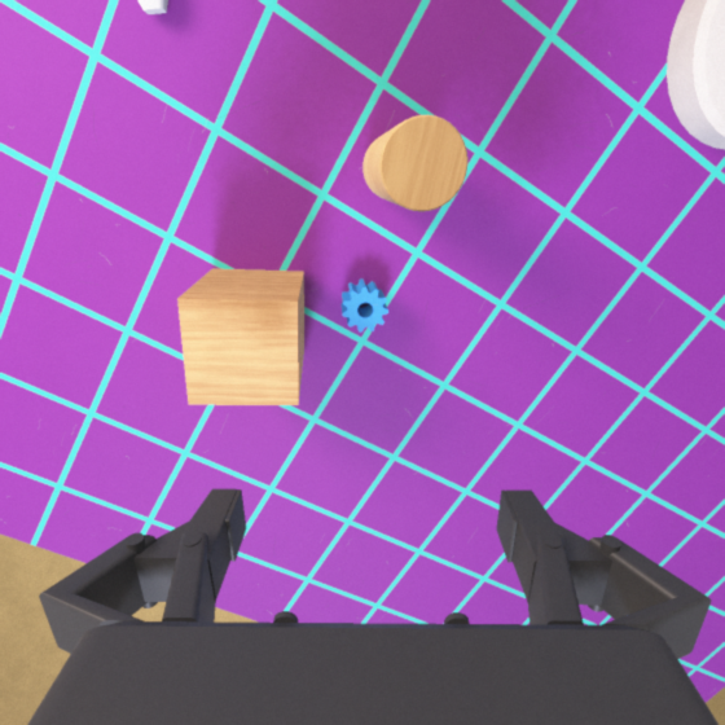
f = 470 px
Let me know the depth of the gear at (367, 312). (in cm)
24.3
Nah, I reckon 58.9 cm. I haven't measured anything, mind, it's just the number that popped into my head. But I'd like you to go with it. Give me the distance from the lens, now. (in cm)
24.3
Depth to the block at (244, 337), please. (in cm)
19
